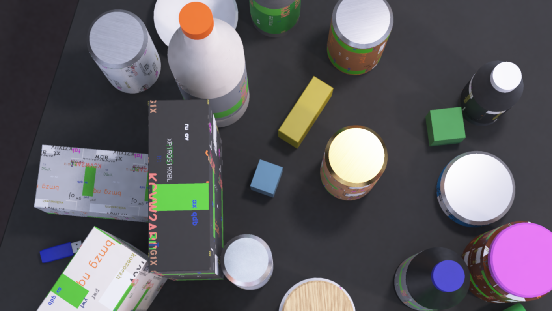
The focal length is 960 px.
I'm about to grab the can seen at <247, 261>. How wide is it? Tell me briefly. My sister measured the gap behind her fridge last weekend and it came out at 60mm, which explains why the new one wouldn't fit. That'd be about 53mm.
